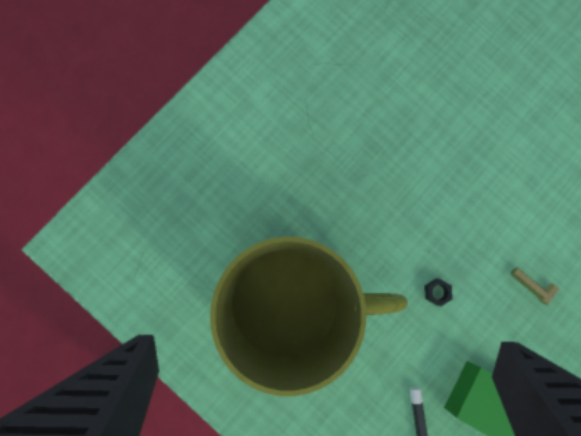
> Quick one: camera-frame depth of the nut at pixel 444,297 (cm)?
36.9
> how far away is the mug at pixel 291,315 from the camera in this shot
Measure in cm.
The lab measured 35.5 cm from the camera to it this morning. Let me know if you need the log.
35.5
